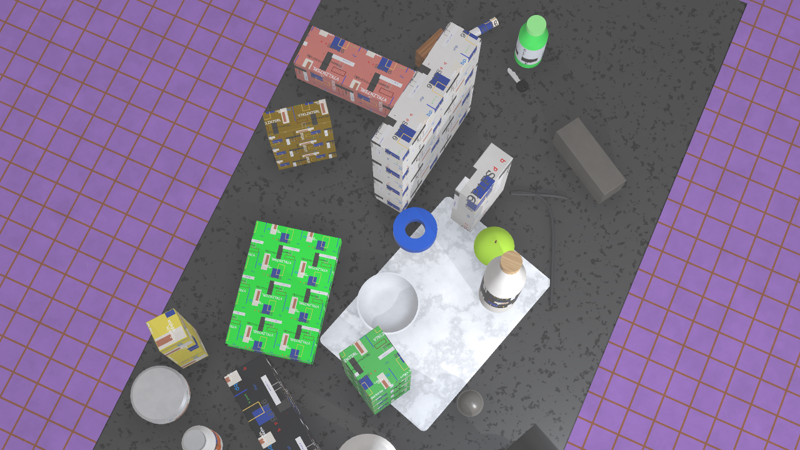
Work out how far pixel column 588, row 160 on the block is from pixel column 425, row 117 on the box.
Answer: 0.35 m
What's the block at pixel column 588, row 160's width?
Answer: 0.06 m
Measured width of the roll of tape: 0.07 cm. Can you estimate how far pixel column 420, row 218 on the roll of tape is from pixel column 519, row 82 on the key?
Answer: 0.28 m
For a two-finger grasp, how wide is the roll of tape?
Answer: That 0.07 cm doesn't fit this picture. I'd estimate 0.07 m.
